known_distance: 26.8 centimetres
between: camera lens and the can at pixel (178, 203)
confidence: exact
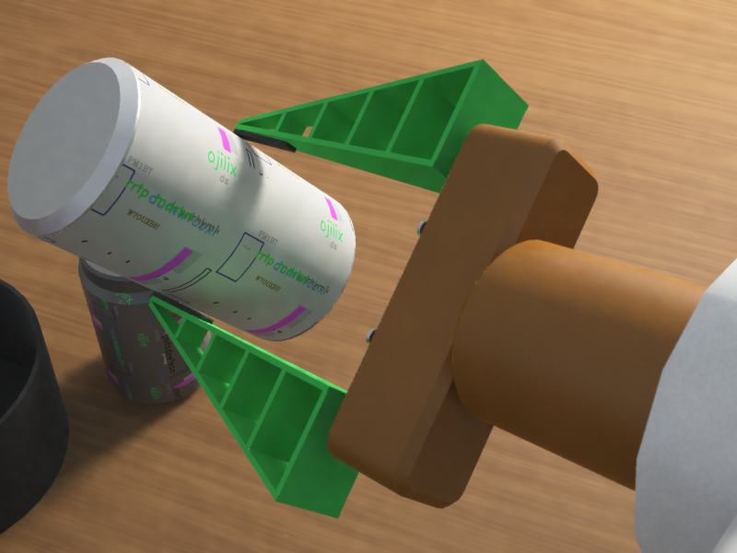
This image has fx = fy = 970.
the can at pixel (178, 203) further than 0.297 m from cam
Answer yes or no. no
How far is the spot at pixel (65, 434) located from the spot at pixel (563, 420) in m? The direct distance between the spot at pixel (65, 434) and the spot at pixel (563, 420) works out to 0.432 m.
